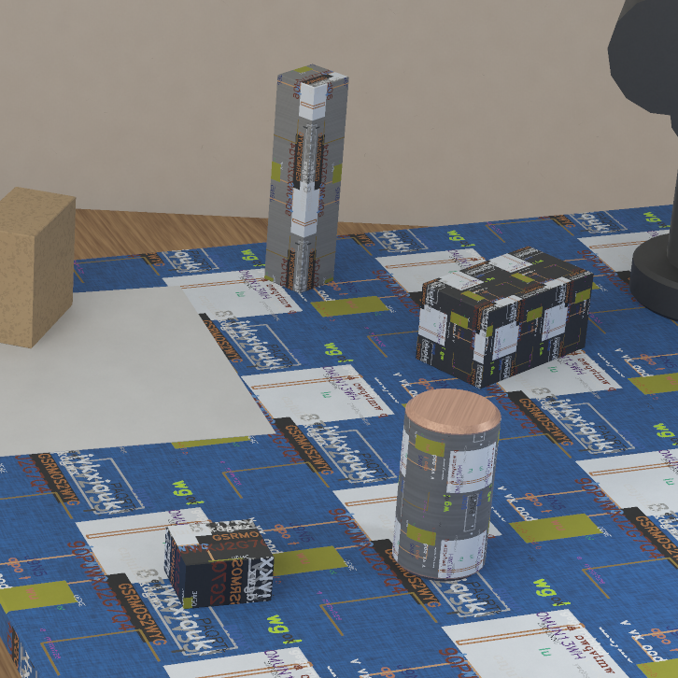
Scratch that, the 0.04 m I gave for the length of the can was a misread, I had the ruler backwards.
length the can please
0.13 m
